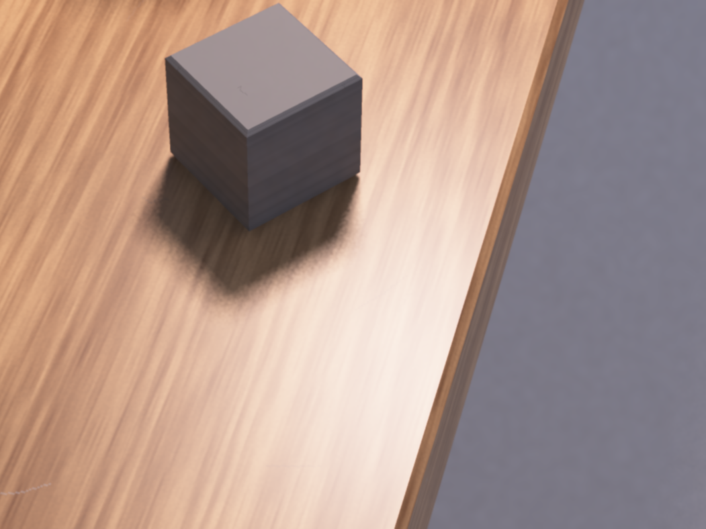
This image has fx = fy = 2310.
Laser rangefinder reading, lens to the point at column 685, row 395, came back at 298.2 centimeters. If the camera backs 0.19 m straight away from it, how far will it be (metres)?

3.172 m.

